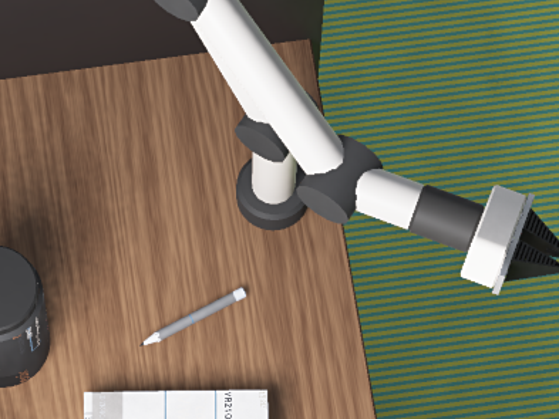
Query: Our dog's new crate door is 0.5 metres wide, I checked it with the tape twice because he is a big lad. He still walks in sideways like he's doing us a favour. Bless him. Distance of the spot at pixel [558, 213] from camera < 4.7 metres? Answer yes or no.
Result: yes
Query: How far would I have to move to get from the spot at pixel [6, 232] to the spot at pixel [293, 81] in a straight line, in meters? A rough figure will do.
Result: 0.4 metres
